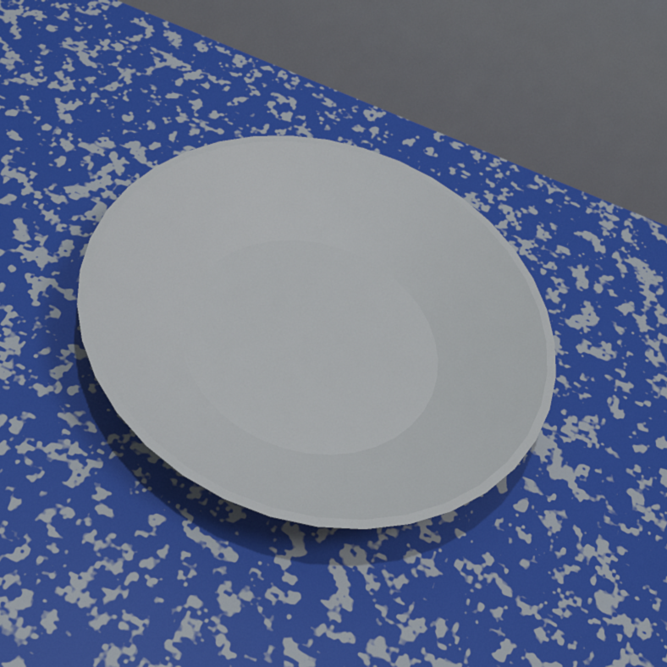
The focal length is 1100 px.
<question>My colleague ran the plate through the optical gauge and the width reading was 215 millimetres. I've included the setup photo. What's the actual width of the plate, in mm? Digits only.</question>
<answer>215</answer>
